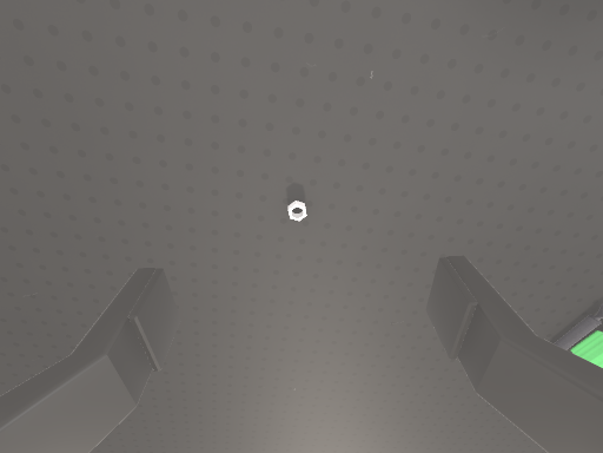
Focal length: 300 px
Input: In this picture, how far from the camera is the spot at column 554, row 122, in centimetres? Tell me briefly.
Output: Roughly 15.5 centimetres from the viewpoint.
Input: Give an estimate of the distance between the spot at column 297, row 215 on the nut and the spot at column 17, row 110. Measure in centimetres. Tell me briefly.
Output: roughly 14.4 centimetres
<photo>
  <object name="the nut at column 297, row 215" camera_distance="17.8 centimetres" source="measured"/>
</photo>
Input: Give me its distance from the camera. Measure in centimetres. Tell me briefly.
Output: The depth is 17.8 centimetres.
